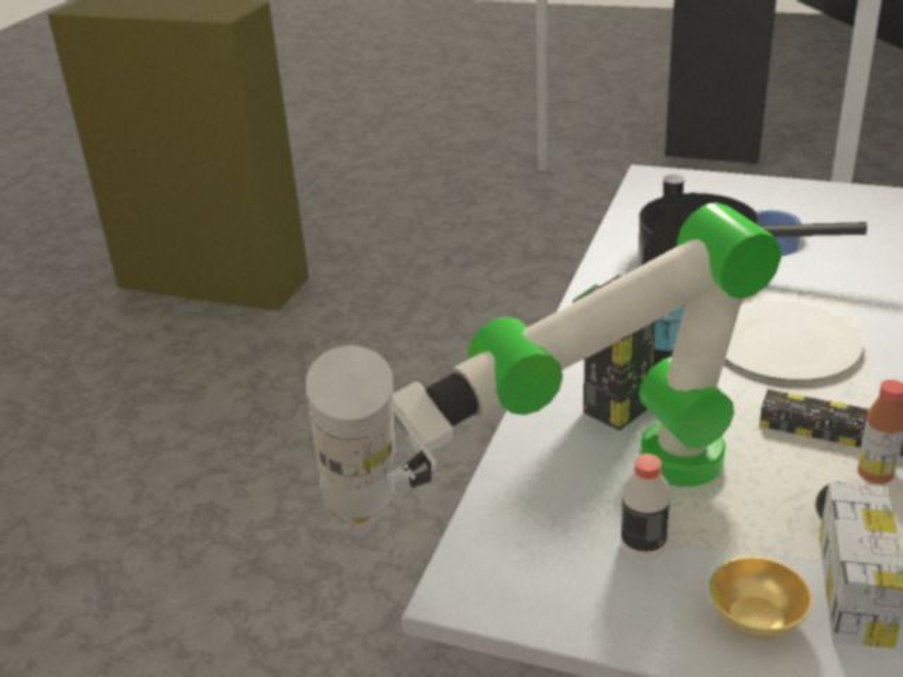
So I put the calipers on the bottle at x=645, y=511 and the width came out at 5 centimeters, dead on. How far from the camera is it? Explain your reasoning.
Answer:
Physical size = 5.0 cm (given)
Edges: (623, 506), (668, 508)
Size in the image = √((668 − 623)² + (508 − 506)²) = 45 px
Focal length ≈ 1050 px
Depth = focal length × physical size ÷ size in the image = 1050 × 5.0 ÷ 45 = 116.7 cm
